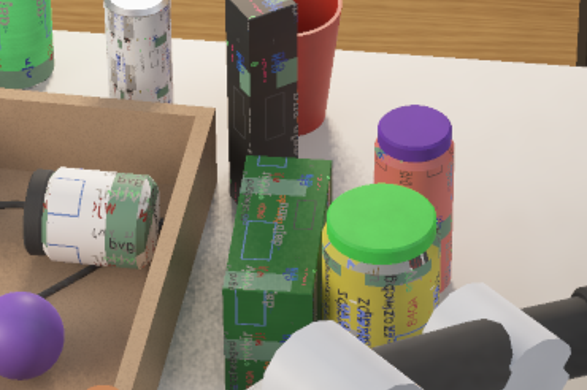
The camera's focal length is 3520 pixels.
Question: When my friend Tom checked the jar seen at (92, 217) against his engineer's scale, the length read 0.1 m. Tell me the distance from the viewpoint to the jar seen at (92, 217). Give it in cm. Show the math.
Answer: Real size = 10.0 cm (from the question)
Edges: (24, 211), (158, 223)
Size in pixels = √((158 − 24)² + (223 − 211)²) = 135 px
Distance = focal length × real size / size in pixels = 3520 × 10.0 / 135 = 260.7 cm
